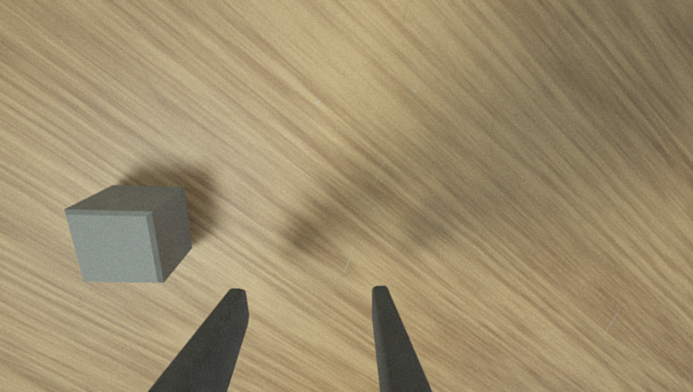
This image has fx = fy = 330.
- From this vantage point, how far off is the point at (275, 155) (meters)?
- Approximately 0.102 meters.
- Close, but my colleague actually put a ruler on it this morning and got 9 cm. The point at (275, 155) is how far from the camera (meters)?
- 0.09 meters.
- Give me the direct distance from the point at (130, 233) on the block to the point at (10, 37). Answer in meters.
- Approximately 0.055 meters.
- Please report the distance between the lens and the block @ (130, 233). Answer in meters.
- Approximately 0.076 meters.
